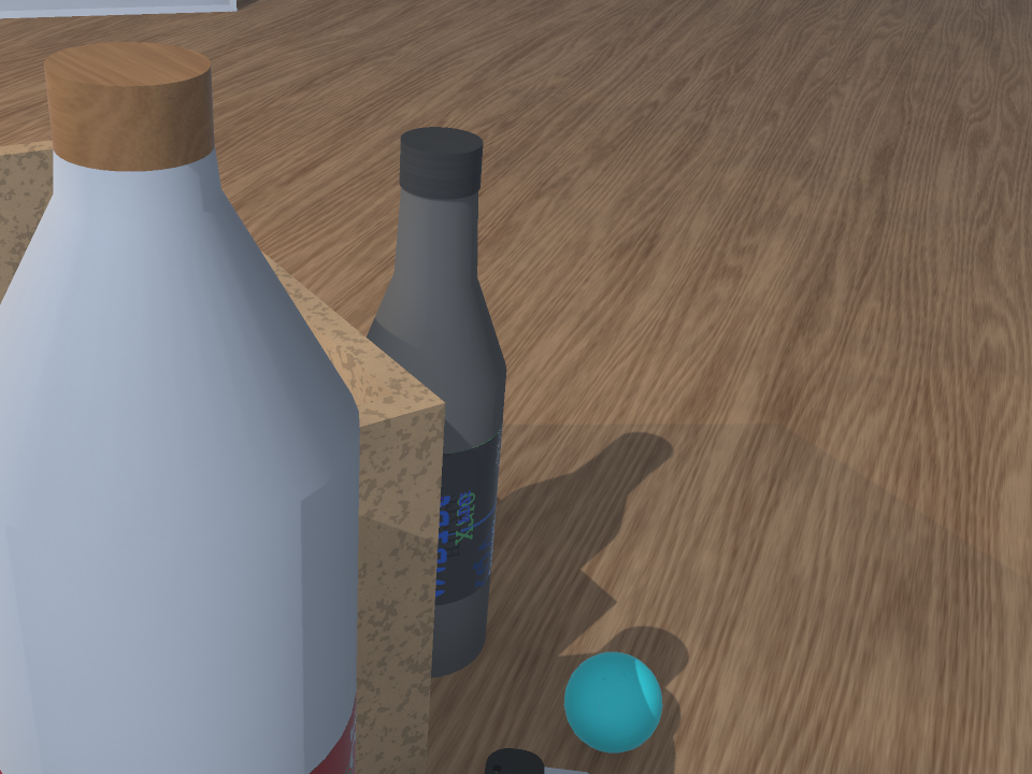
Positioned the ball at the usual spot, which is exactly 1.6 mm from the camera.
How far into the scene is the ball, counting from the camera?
That 1.6 mm doesn't fit this picture. I'd estimate 494 mm.
